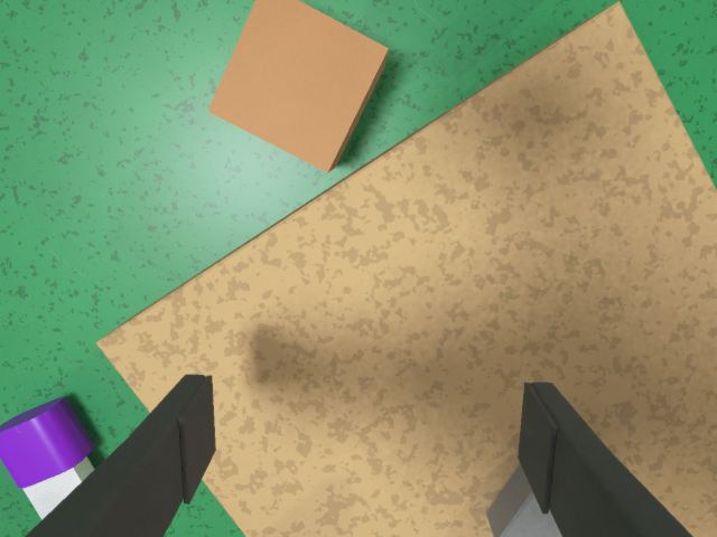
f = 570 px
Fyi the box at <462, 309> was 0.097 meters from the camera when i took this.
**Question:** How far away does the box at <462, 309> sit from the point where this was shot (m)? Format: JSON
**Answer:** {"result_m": 0.097}

